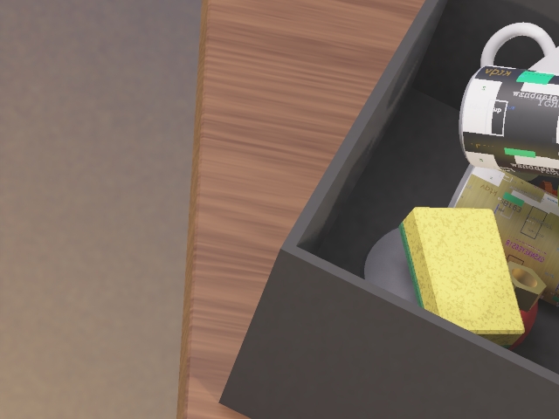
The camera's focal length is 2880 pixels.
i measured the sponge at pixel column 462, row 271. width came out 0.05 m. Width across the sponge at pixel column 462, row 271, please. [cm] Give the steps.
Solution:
Actual size: about 5.0 cm, as given
There's nothing to calculate: the width is 5.0 cm.
